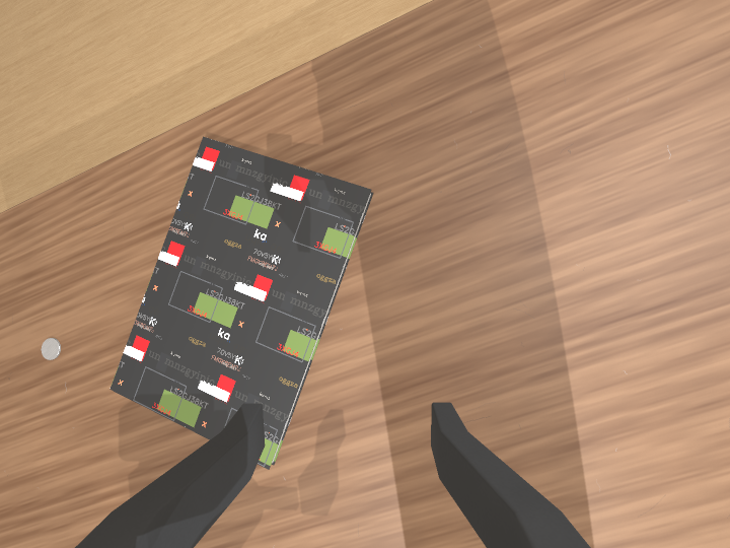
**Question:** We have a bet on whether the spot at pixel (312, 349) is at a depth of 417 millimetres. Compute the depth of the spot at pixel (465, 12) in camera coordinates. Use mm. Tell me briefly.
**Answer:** Maybe 333 millimetres.

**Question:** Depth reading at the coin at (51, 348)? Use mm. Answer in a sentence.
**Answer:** It's roughly 386 millimetres from the lens.

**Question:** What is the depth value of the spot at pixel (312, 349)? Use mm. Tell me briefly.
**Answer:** Estimated at 325 millimetres.

